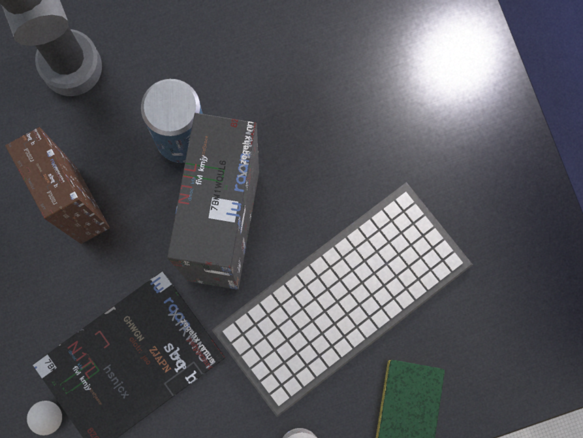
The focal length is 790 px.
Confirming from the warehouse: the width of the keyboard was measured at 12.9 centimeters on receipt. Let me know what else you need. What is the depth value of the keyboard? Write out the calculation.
True size ~ 12.9 cm (given)
Opposite edges: (309, 256), (375, 341)
Apparent size = sqrt((375 - 309)**2 + (341 - 256)**2) = 108 px
Distance from the camera = focal length * true size / apparent size = 790 * 12.9 / 108 = 94.4 cm
